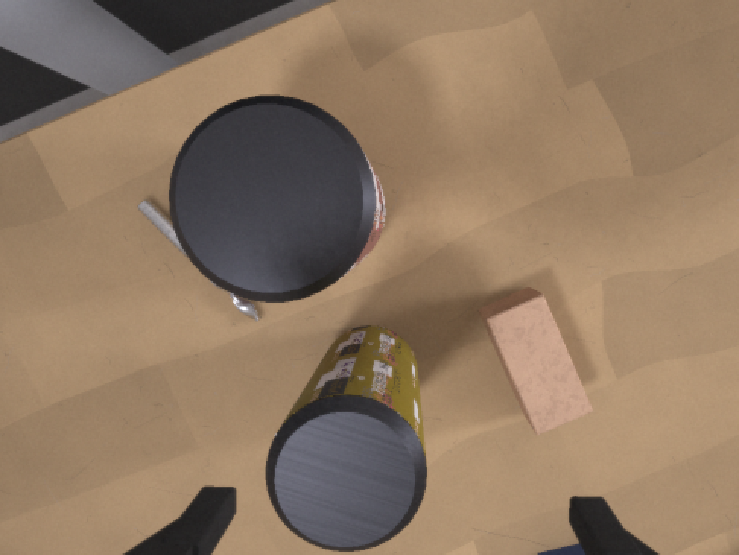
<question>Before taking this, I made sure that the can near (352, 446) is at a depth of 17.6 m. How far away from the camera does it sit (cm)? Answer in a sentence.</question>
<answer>Roughly 17.6 cm. The 17.6 m figure must have the wrong number or unit.</answer>
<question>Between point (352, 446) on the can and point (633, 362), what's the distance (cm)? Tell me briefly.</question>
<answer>Roughly 19.9 cm in a straight line.</answer>
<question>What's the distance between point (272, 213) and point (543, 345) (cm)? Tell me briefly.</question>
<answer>15.3 cm</answer>
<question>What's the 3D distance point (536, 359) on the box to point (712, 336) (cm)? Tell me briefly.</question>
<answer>Somewhere around 11.3 cm.</answer>
